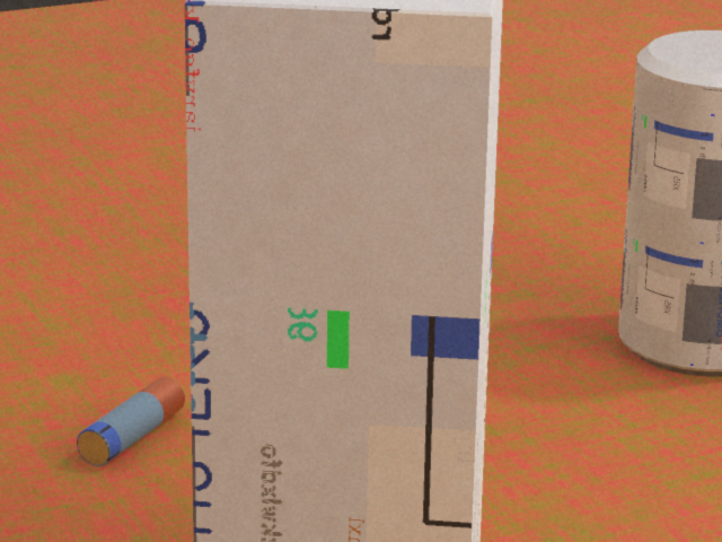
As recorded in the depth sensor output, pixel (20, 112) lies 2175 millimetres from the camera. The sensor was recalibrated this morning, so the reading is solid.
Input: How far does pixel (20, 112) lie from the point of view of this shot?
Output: 2175 millimetres
